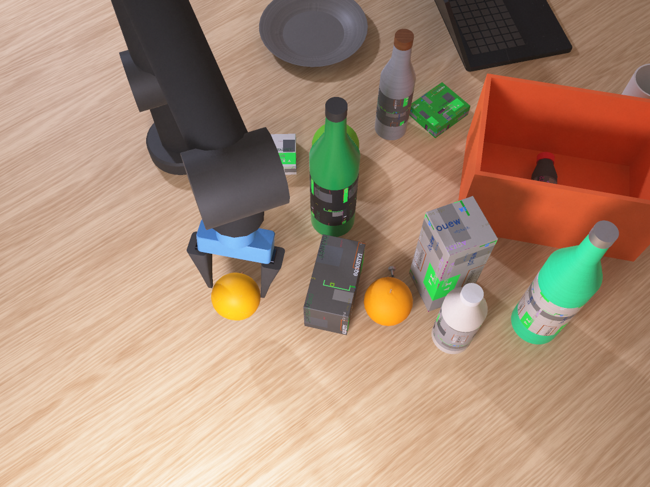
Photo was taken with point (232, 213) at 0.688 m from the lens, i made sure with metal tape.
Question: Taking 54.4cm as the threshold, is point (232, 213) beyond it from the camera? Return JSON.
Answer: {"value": true}

